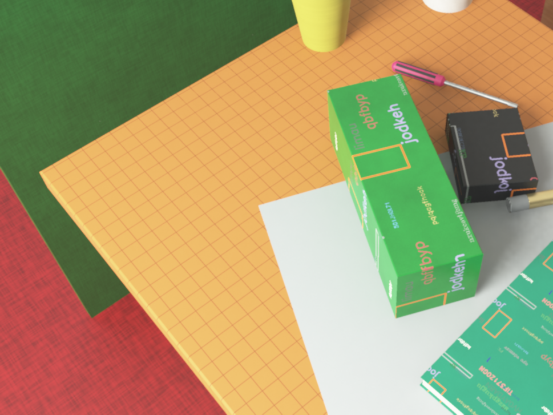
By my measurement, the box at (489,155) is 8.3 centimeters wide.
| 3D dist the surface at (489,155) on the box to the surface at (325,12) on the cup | 25.7 centimeters. |
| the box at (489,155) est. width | 8.3 centimeters. |
